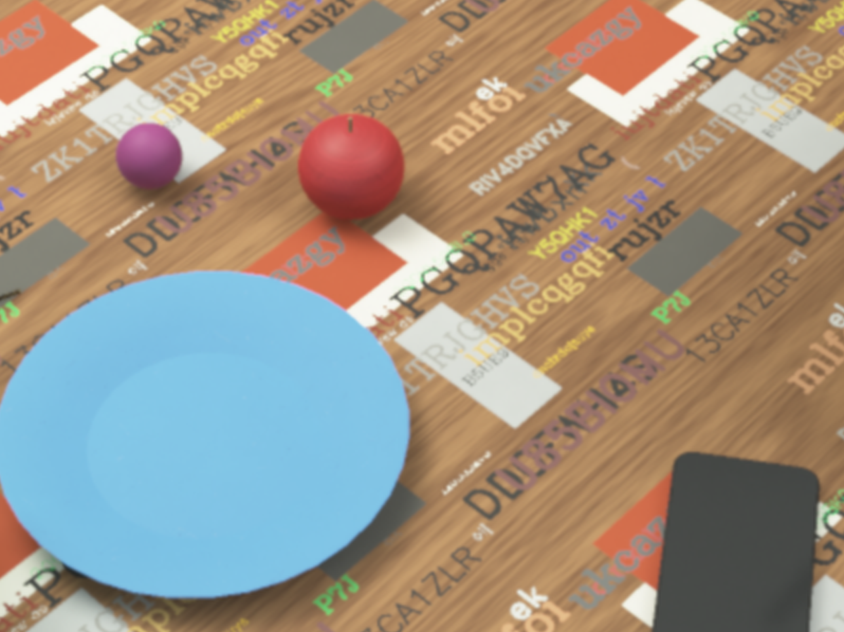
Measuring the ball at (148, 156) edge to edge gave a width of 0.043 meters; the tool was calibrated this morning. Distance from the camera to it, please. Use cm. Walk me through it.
True span ≈ 4.3 cm, as given
Edge pixels: (116, 155), (181, 155)
Apparent span = 181 - 116 = 65 px
Focal length ≈ 2220 px
Distance from the camera = focal length · true span / apparent span = 2220 · 4.3 / 65 = 146.9 cm
